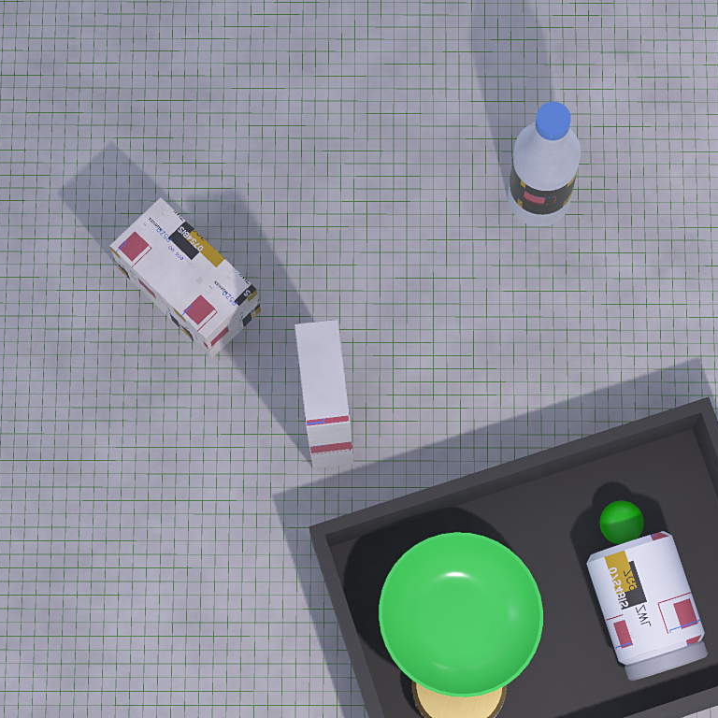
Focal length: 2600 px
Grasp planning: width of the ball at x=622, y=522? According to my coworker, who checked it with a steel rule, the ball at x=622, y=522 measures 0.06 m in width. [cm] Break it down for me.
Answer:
True size ≈ 6.0 cm (from the question)
Answer: 6.0 cm
